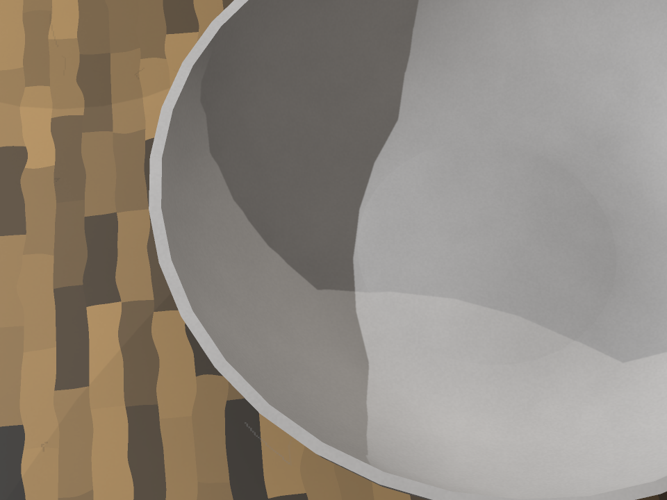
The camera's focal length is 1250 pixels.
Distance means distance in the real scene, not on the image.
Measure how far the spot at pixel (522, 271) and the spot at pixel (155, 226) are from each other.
103 mm.

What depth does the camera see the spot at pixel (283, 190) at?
345 mm.

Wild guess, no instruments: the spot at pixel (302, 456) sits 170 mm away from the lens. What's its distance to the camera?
316 mm.

